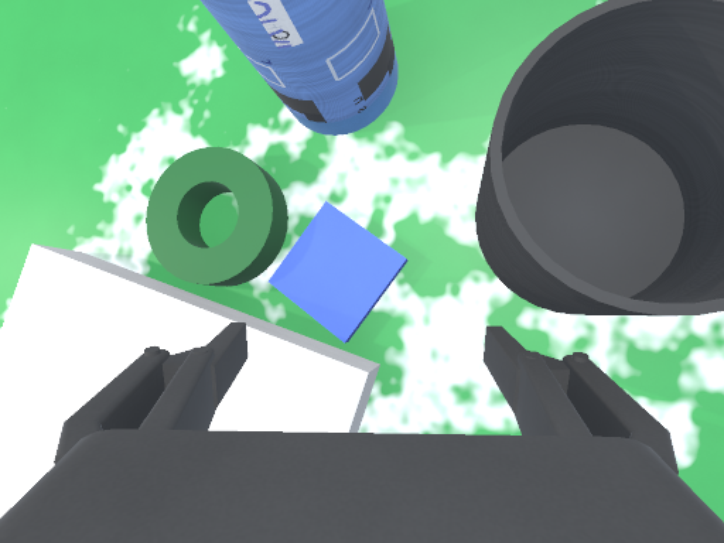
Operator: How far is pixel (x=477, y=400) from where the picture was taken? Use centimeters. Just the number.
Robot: 18.9
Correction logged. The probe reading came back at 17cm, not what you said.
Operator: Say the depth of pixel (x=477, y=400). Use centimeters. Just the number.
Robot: 17
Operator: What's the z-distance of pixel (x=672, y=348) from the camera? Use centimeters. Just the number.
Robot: 15.8
